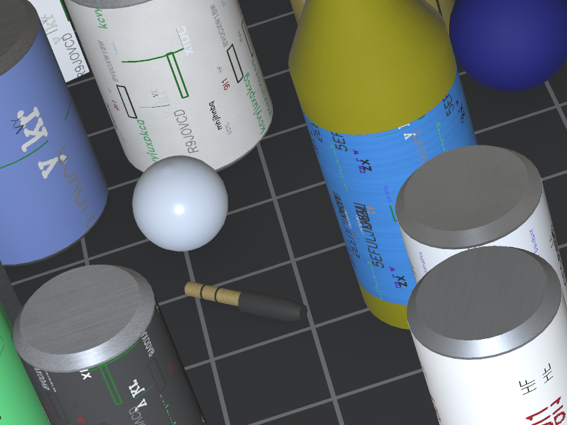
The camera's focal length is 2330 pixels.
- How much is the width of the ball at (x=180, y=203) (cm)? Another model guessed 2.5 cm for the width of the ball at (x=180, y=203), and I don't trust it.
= 4.2
